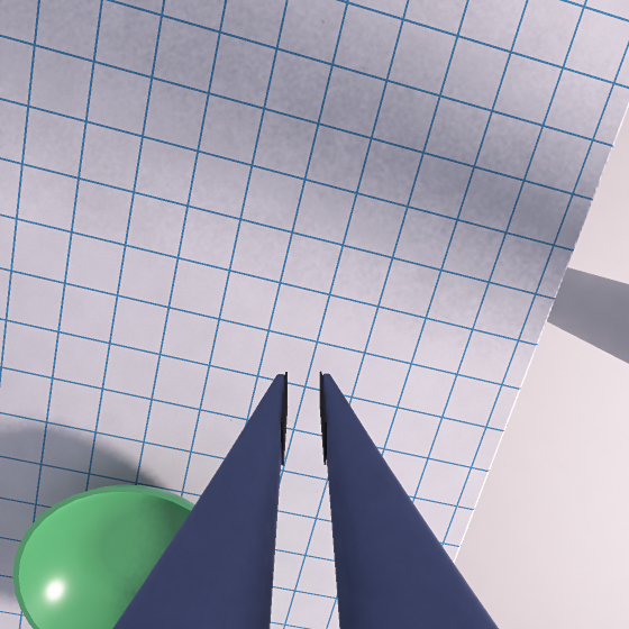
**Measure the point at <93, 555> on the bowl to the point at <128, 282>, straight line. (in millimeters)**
165 millimetres.

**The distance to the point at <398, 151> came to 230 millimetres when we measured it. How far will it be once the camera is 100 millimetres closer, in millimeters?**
130 millimetres.

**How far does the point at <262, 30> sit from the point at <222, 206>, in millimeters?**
80 millimetres.

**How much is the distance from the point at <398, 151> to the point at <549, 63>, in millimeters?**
80 millimetres.

